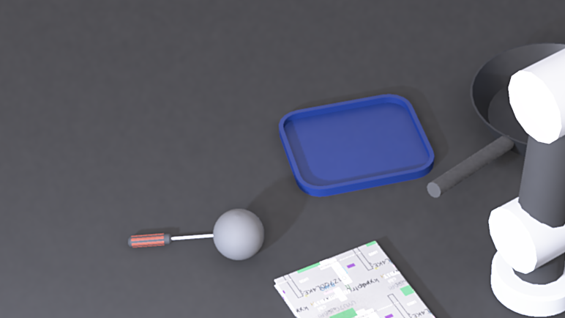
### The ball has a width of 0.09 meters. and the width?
0.09 meters

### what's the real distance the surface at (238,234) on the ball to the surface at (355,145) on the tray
0.39 meters

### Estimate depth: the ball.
2.83 meters

